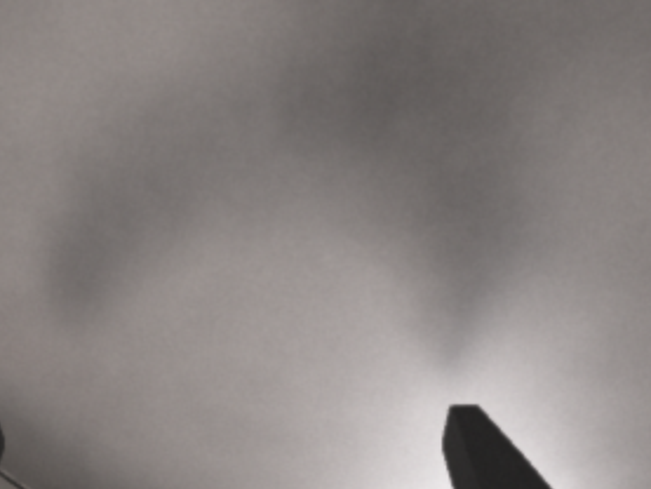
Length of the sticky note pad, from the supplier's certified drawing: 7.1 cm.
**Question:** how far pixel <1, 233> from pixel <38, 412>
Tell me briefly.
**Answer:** Straight-line distance, pixel <1, 233> to pixel <38, 412>: 4.4 cm.

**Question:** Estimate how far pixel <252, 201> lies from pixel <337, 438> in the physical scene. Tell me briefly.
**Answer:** The Euclidean distance from pixel <337, 438> to pixel <252, 201> measures 5.3 cm.

